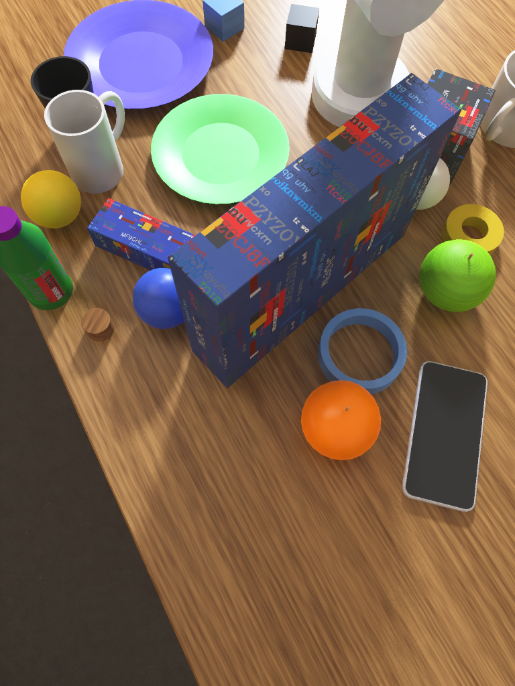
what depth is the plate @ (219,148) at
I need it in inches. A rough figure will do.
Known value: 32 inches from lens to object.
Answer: 32 inches
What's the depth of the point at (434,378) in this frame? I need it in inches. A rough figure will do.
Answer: Roughly 27 inches
